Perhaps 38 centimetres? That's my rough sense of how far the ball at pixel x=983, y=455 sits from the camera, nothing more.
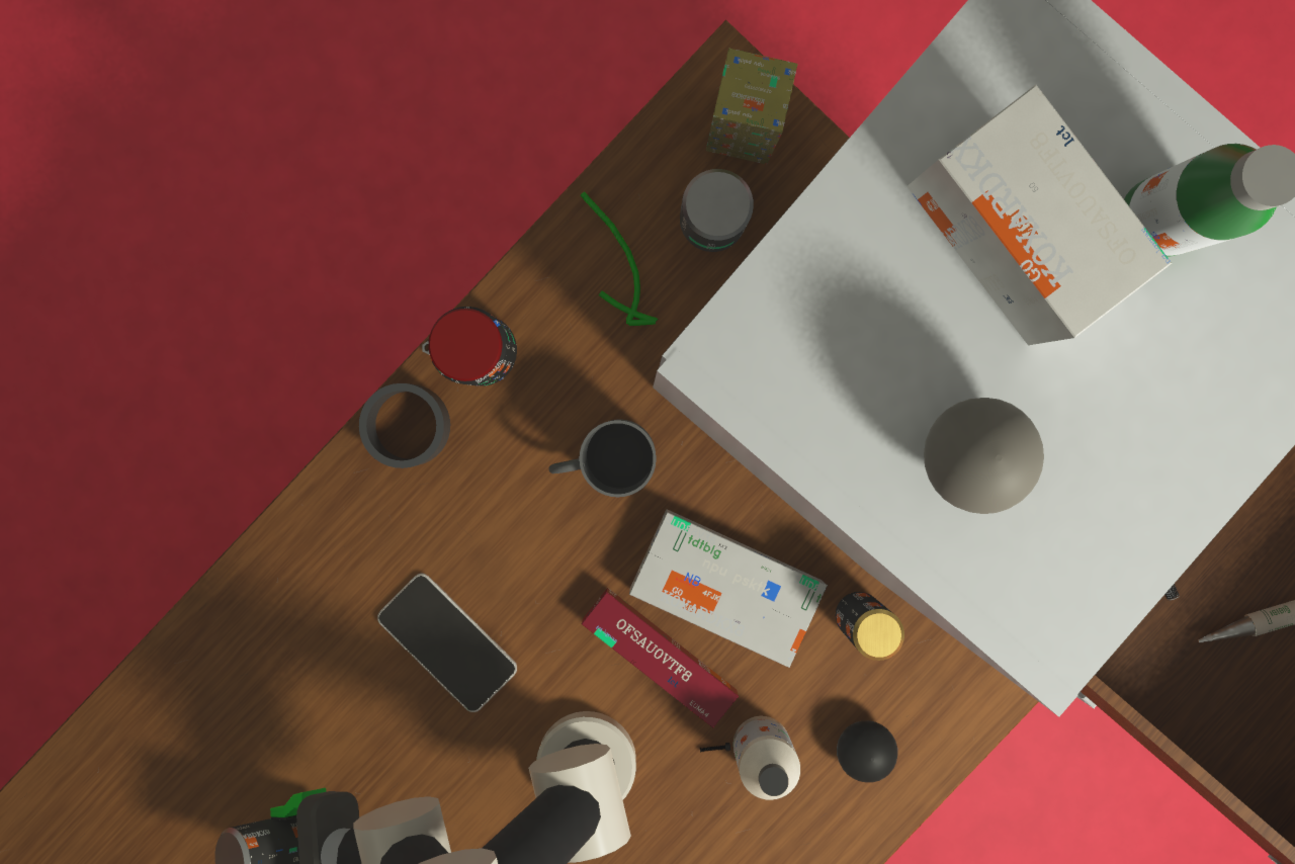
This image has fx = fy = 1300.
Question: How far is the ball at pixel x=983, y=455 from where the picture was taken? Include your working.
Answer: True size: about 6.5 cm
Edges: (924, 455), (1043, 455)
Size in pixels = 1043 - 924 = 119 px
Distance from the camera = focal length * true size / size in pixels = 1300 * 6.5 / 119 = 71.0 cm
